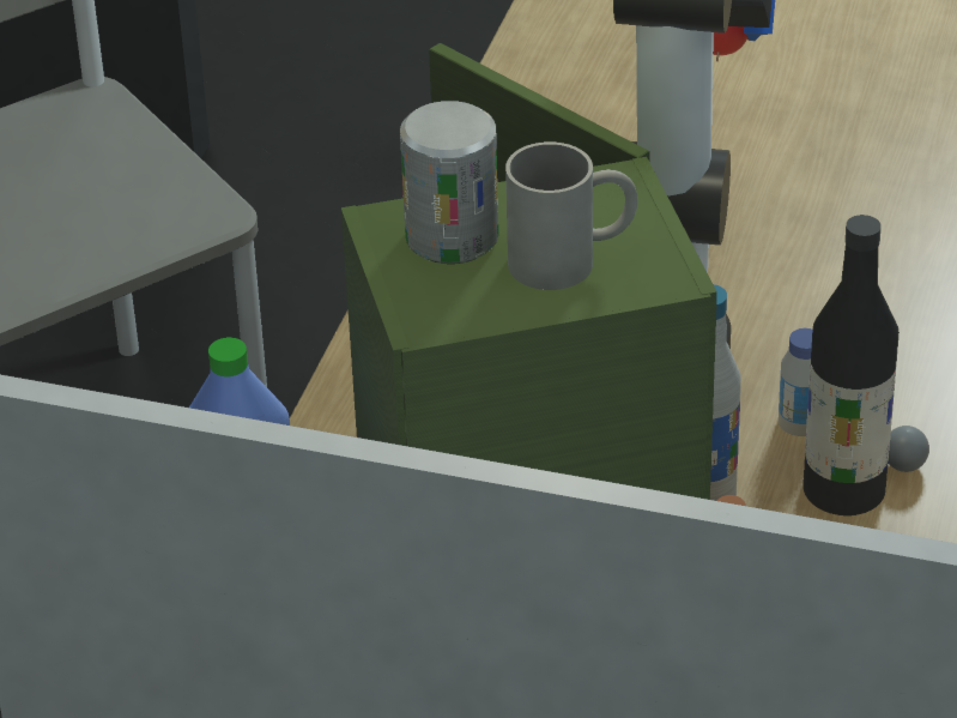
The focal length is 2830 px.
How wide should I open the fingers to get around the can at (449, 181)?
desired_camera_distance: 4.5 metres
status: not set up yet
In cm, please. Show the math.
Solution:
Depth: about 219.0 cm
Opposite edges: (402, 183), (496, 181)
Apparent size = sqrt((496 - 402)^2 + (183 - 181)^2) = 94 px
Physical size = depth * apparent size / focal length = 219.0 * 94 / 2830 = 7.3 cm
